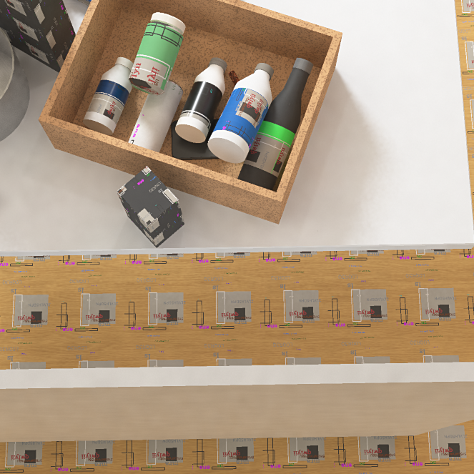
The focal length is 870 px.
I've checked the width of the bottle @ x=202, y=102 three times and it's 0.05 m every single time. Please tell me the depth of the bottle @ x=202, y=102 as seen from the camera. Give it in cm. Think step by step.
Real span: about 5.0 cm, as given
Edges: (189, 93), (218, 105)
Span in pixels = sqrt((218 - 189)^2 + (105 - 93)^2) = 31 px
Depth = focal length * real span / span in pixels = 870 * 5.0 / 31 = 140.3 cm
